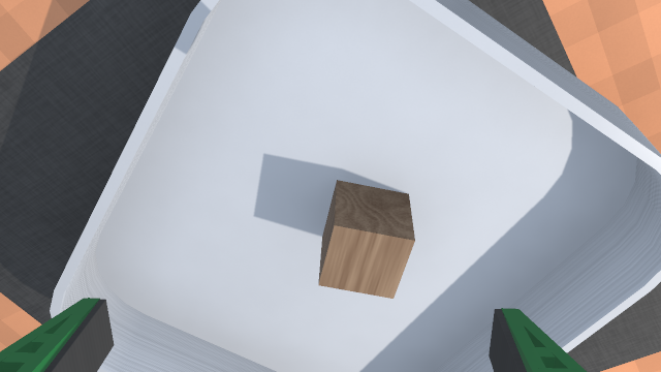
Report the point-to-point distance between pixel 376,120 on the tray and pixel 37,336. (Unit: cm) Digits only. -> 16.9
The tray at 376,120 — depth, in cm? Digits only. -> 25.7
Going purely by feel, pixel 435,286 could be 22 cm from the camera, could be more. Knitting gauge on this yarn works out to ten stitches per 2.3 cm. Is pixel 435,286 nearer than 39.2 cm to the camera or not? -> yes
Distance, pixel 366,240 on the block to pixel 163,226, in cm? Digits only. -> 11.4
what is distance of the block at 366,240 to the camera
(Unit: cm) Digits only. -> 24.9
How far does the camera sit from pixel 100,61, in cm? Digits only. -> 24.9
